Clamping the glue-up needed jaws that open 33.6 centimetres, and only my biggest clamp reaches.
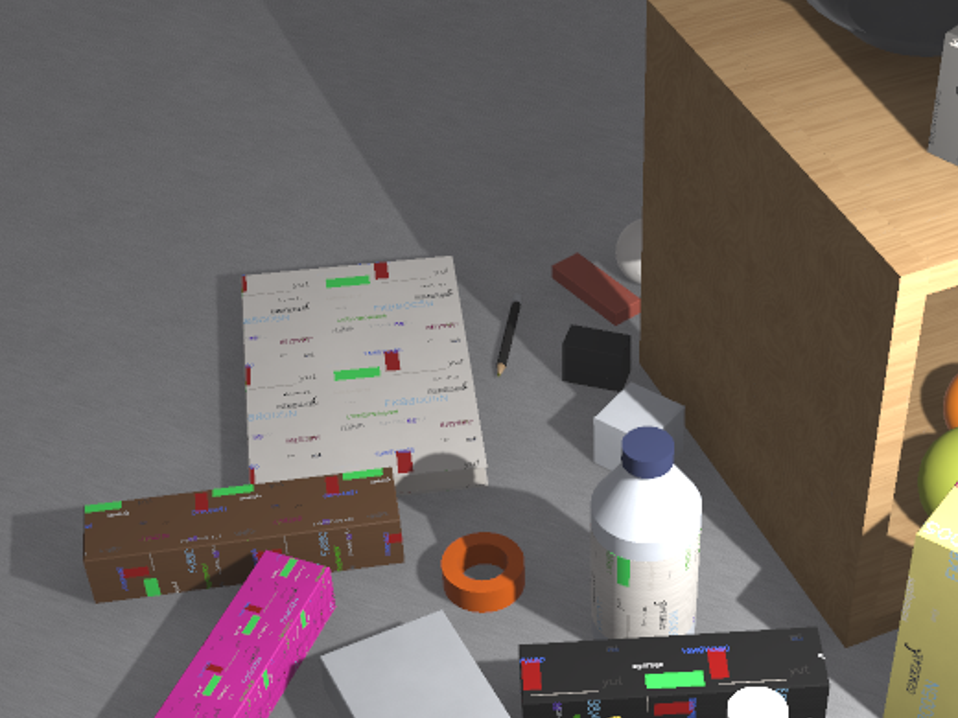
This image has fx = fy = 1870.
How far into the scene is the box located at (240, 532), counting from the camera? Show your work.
Real size ≈ 19.6 cm
Edge pixels: (84, 555), (398, 515)
Size in pixels = sqrt((398 - 84)^2 + (555 - 515)^2) = 317 px
Distance from the camera = focal length * real size / size in pixels = 1870 * 19.6 / 317 = 115.6 cm
